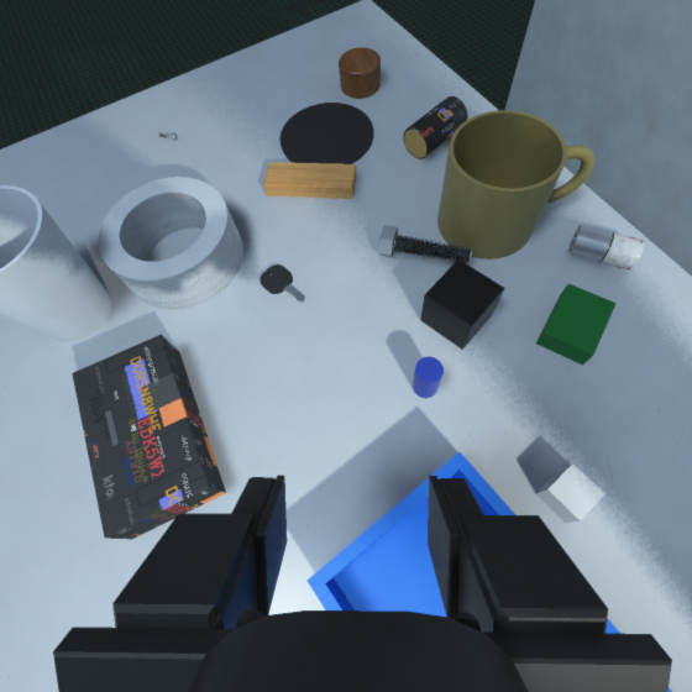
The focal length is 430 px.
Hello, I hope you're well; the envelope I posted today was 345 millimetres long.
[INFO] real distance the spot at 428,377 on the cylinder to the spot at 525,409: 84 millimetres
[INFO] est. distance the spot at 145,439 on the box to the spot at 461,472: 217 millimetres
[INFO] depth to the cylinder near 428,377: 305 millimetres
